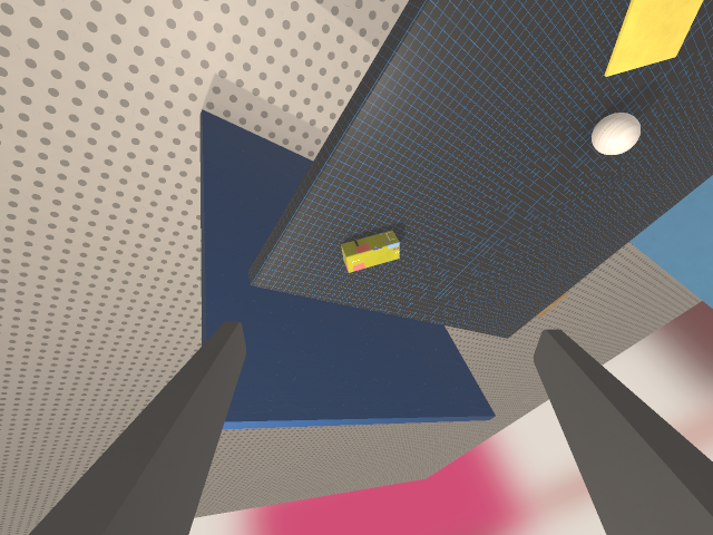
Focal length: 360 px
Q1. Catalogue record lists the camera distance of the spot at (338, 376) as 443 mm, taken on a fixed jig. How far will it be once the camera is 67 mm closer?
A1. That comes to 376 mm.

